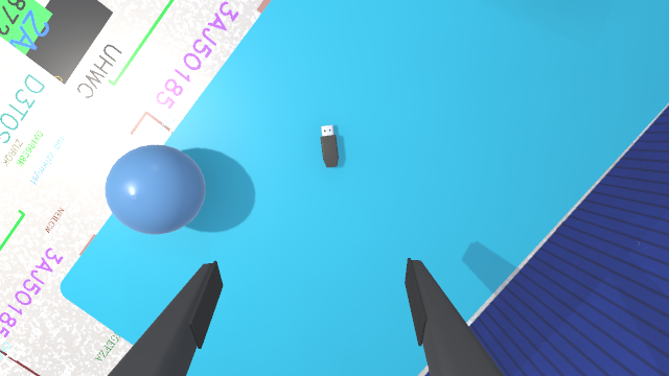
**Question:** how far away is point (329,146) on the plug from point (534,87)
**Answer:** The Euclidean distance from point (329,146) on the plug to point (534,87) measures 14.9 cm.

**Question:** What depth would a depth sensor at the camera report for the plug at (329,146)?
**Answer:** The plug at (329,146) sits 24.5 cm from the camera.

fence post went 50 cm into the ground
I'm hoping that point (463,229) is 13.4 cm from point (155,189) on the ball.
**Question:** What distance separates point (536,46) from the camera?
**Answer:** Relative to the camera, point (536,46) sits at a depth of 24.4 cm.

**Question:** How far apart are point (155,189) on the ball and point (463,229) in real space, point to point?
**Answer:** The vector from point (155,189) on the ball to point (463,229) has a length of 20.7 cm.

